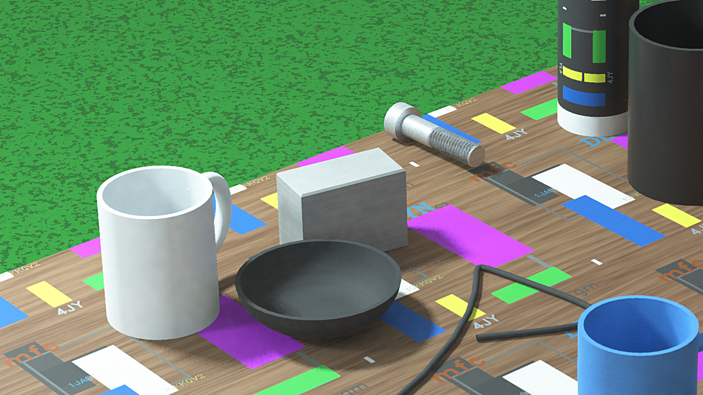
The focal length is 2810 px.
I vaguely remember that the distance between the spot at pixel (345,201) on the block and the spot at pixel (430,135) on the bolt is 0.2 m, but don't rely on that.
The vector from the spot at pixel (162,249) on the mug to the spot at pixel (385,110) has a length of 1.77 m.
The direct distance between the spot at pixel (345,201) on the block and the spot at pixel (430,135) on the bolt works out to 0.16 m.
